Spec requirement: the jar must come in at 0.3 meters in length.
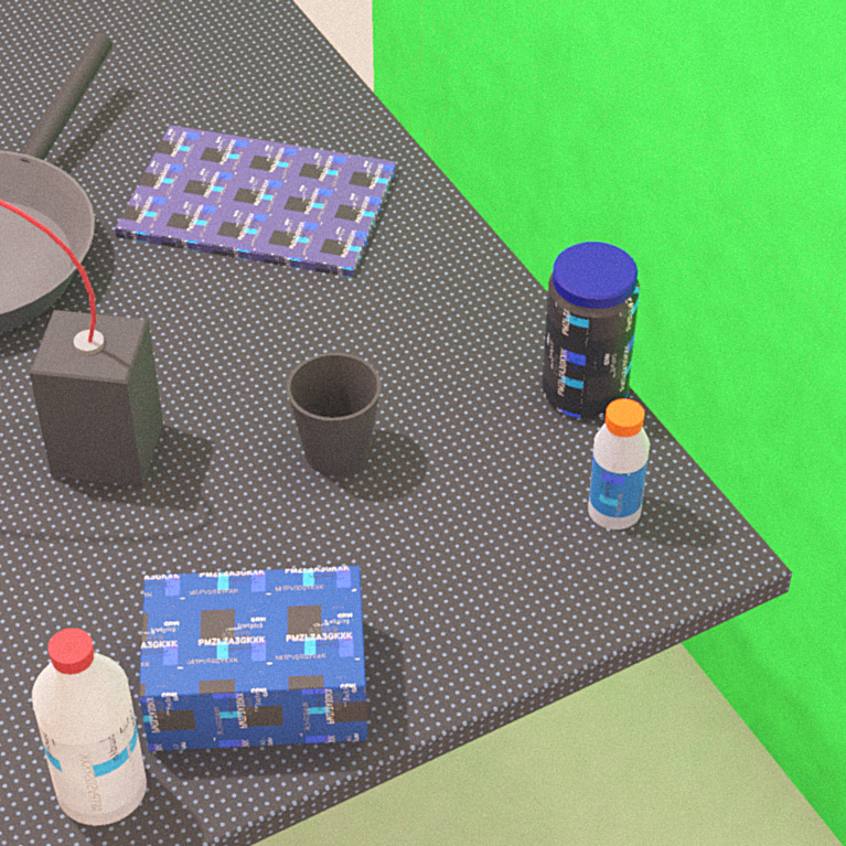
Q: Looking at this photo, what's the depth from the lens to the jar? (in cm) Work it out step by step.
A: Physical span ≈ 15.8 cm
Edge pixels: (585, 417), (596, 241)
Span in pixels = sqrt((596 - 585)^2 + (417 - 241)^2) = 176 px
Focal length ≈ 1990 px
Distance = focal length * physical span / span in pixels = 1990 * 15.8 / 176 = 178.6 cm
